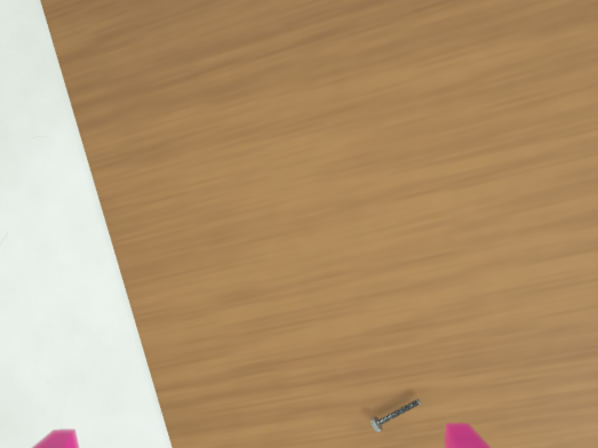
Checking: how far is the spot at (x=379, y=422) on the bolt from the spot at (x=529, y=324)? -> ~3.4 in
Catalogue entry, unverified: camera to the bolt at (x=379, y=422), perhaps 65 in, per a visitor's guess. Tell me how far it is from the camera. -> I'd say 11.7 in.
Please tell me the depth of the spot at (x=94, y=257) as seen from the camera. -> It's 13 in away.
